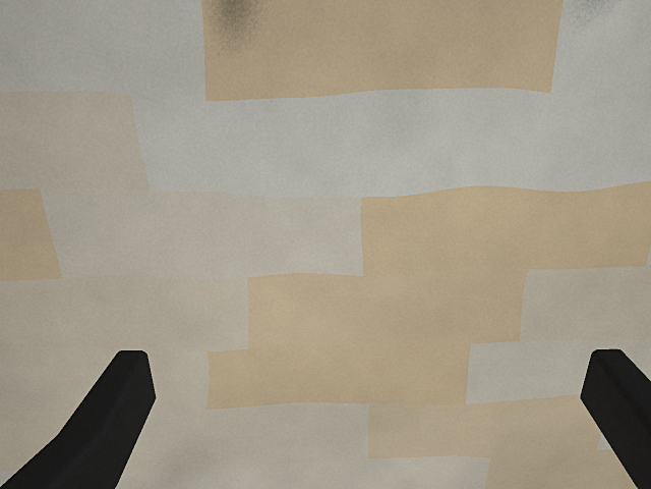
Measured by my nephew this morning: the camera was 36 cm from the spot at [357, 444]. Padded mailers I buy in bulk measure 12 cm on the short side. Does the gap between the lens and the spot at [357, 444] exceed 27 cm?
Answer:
Yes.
